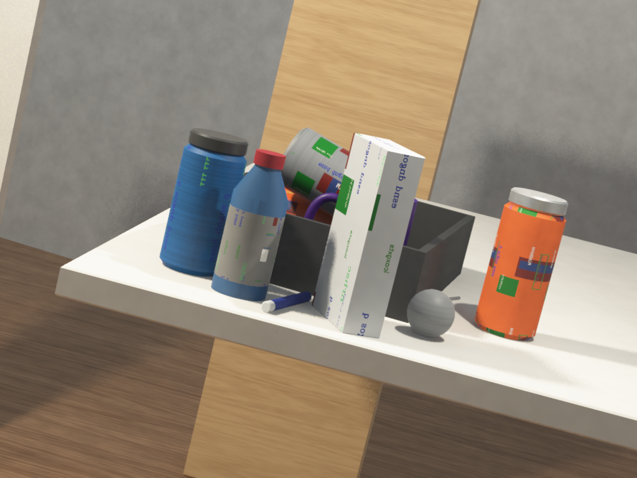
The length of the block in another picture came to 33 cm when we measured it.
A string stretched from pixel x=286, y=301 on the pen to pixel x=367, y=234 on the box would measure 11 cm.
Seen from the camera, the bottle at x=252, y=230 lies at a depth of 147 cm.
